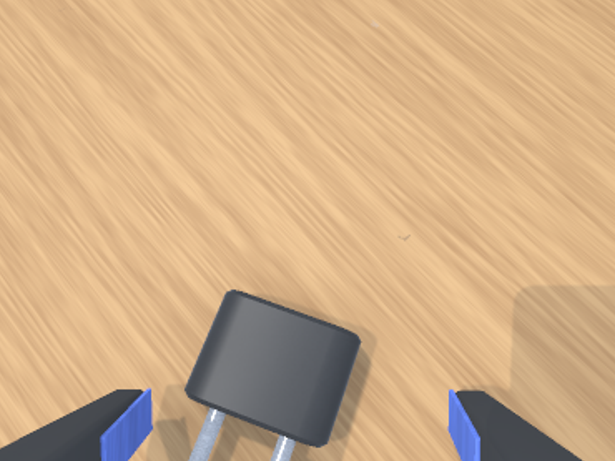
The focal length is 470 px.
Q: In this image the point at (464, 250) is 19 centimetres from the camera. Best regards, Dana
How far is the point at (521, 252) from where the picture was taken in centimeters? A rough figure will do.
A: Approx. 19 centimetres
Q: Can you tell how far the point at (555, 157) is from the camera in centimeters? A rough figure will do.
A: Approx. 20 centimetres
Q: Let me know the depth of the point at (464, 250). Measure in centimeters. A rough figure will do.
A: 19 centimetres
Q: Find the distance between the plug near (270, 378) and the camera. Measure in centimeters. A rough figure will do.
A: Approx. 16 centimetres
